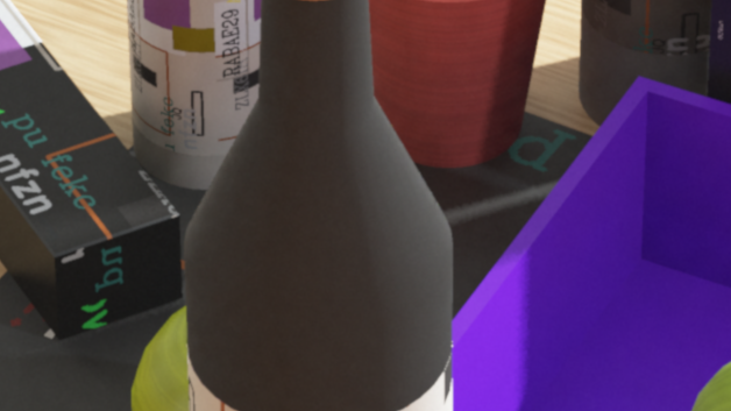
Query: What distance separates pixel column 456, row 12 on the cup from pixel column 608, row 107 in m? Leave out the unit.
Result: 0.09
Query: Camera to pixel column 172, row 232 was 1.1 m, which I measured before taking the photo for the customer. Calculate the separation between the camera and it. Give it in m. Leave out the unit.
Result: 1.1
